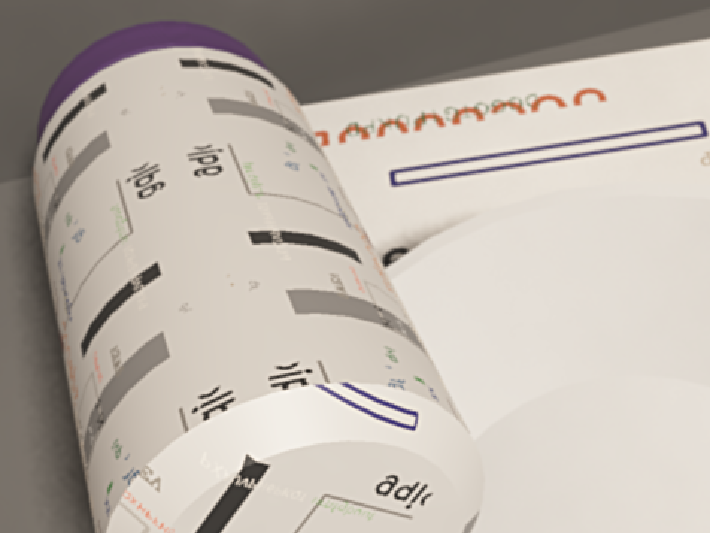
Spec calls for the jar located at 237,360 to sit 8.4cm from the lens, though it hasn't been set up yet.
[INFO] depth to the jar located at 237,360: 18.7cm
